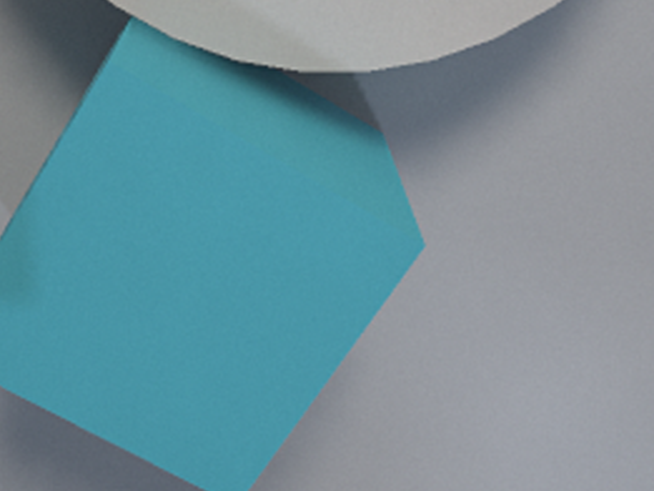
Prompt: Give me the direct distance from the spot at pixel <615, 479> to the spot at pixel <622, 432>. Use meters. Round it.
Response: about 0.01 m

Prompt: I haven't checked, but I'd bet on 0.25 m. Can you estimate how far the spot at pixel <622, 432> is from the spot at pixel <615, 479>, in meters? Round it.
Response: about 0.01 m

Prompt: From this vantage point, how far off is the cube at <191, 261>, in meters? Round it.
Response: about 0.13 m

